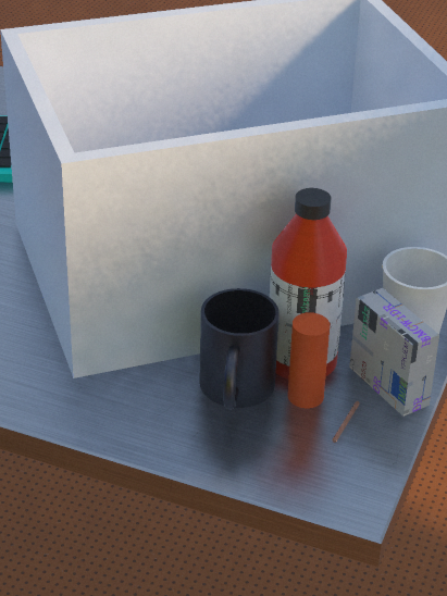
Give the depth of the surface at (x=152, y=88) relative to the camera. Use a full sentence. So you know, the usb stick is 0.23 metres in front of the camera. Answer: The range from the camera to the surface at (x=152, y=88) is 1.285 metres.
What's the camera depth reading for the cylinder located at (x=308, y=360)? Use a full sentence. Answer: The camera sees the cylinder located at (x=308, y=360) at a depth of 1.088 metres.
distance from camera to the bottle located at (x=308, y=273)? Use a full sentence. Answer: The range from the camera to the bottle located at (x=308, y=273) is 1.078 metres.
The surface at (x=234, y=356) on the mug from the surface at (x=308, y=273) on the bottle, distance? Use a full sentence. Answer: Measured in 3D, the distance from the surface at (x=234, y=356) on the mug to the surface at (x=308, y=273) on the bottle is 0.093 metres.
